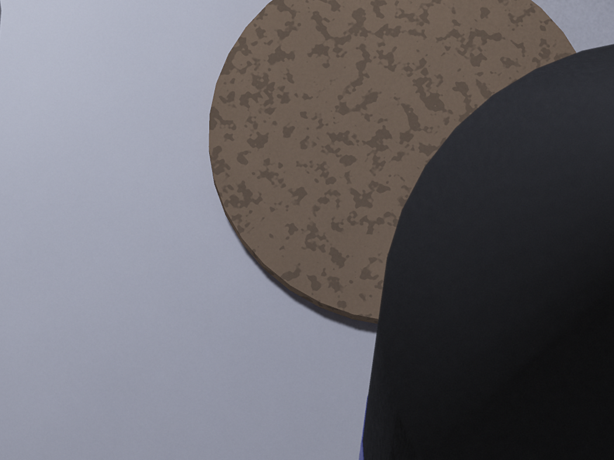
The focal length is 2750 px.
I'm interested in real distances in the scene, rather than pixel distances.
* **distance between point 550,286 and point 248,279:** 0.29 metres
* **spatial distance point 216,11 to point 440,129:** 0.06 metres
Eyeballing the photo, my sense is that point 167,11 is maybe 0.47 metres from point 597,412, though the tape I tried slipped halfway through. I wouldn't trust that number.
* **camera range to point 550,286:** 0.36 metres
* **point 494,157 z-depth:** 0.38 metres
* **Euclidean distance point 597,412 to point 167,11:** 0.32 metres
